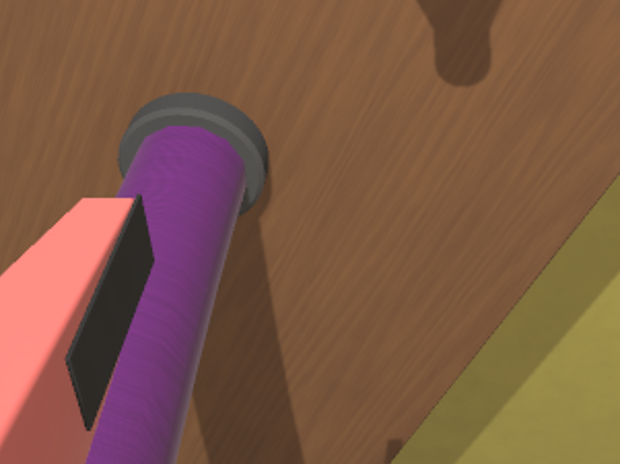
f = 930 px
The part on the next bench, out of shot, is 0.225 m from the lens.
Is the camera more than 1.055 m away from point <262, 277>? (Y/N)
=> N
